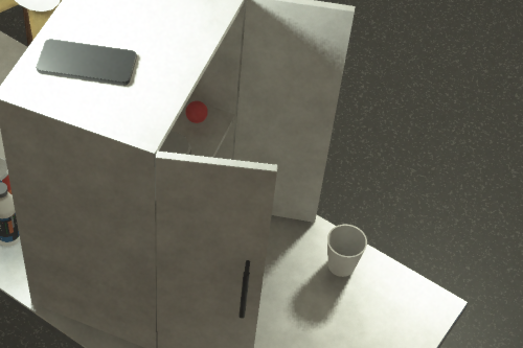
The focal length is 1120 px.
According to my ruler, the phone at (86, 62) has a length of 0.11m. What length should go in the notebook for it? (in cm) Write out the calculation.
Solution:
True size = 11.0 cm (as stated)
Answer: 11.0 cm
